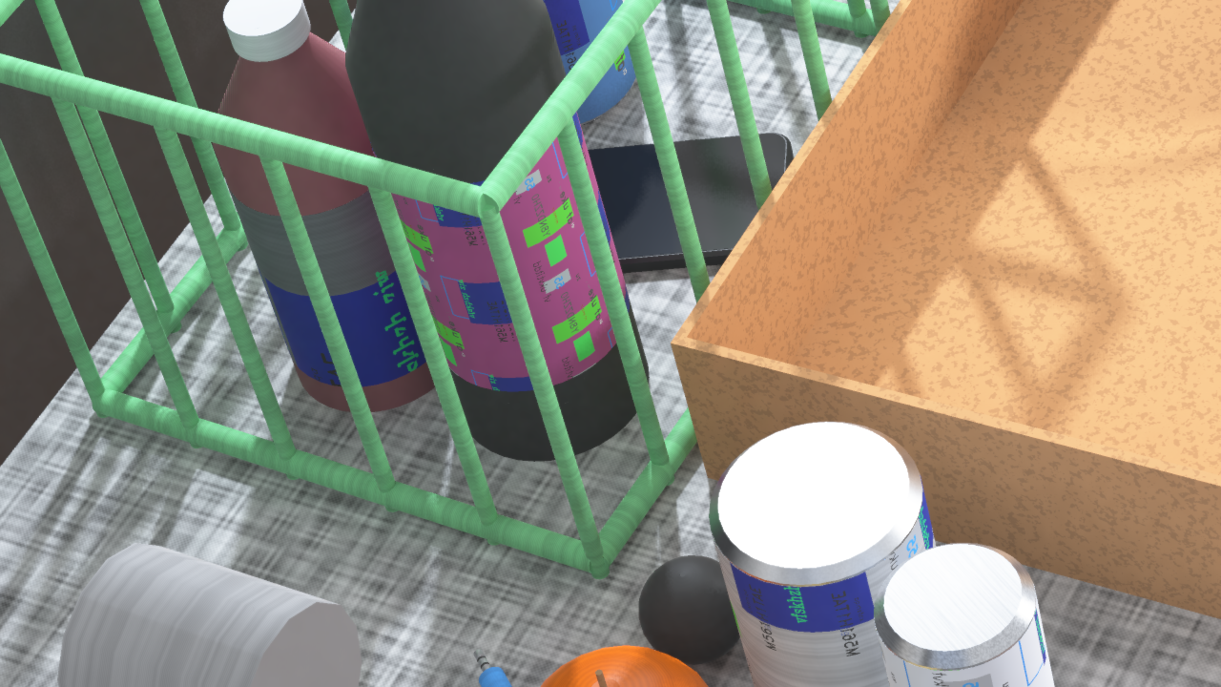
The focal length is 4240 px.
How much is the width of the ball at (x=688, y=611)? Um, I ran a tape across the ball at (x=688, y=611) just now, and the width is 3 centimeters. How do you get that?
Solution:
Actual size ≈ 3.0 cm, as given
So the width is 3.0 cm.
